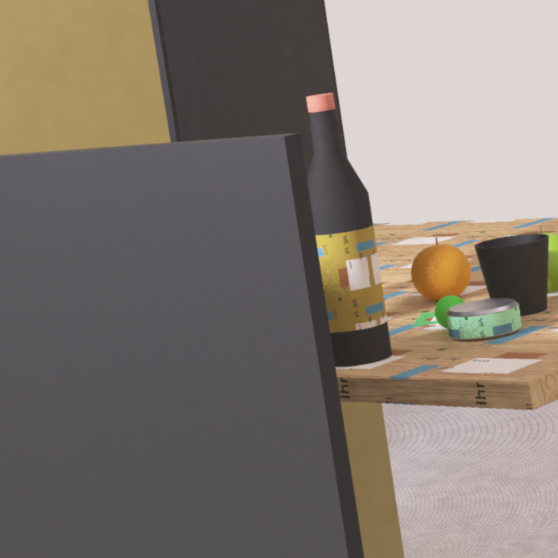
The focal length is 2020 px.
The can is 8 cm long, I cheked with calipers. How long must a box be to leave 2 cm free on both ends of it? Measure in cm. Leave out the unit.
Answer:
12
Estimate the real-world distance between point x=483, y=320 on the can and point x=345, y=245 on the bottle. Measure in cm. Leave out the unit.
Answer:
18
